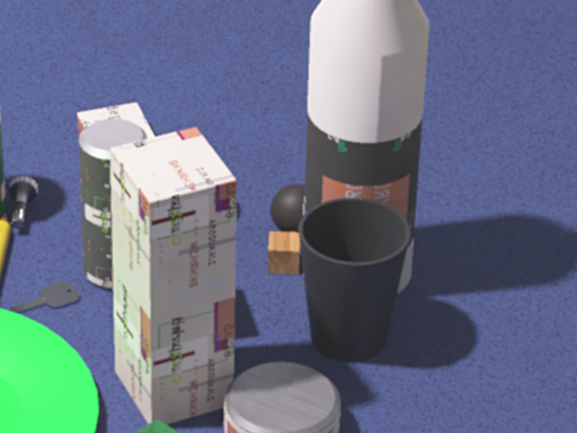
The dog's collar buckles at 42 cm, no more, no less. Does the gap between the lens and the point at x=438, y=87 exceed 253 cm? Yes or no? No
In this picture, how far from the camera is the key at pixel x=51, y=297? The depth of the key at pixel x=51, y=297 is 190 cm.
